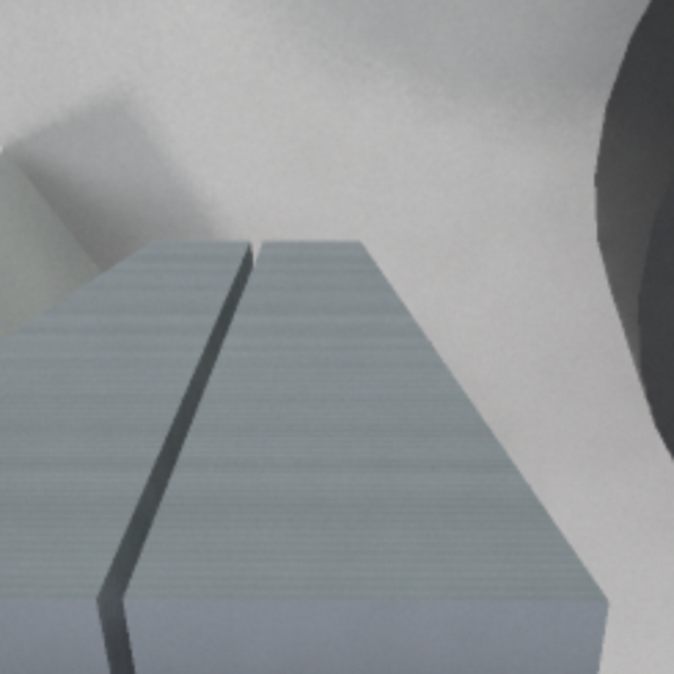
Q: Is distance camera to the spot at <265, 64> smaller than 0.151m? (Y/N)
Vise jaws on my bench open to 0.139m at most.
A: Y.
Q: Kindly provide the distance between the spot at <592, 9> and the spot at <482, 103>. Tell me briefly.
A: The straight-line distance between the spot at <592, 9> and the spot at <482, 103> is 0.016m.
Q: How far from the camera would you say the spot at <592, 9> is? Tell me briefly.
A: The z-distance from the camera to the spot at <592, 9> is 0.122m.
